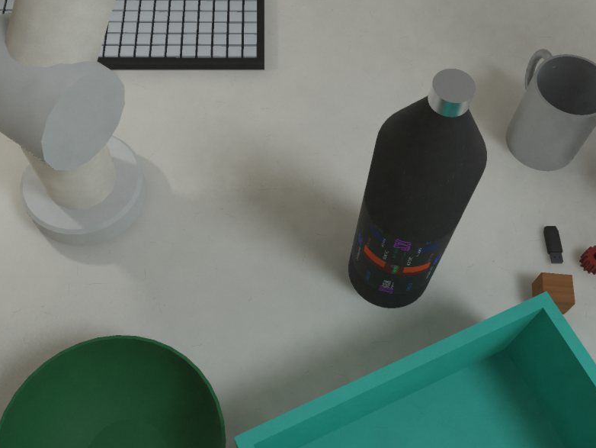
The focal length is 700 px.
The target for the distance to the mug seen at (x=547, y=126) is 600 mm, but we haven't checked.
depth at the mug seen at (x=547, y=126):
760 mm
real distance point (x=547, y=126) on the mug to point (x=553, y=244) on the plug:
129 mm
